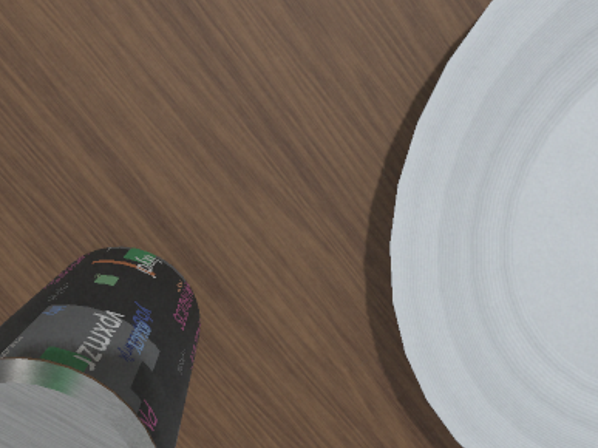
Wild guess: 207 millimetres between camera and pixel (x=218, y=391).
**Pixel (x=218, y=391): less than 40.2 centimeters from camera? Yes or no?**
Yes.

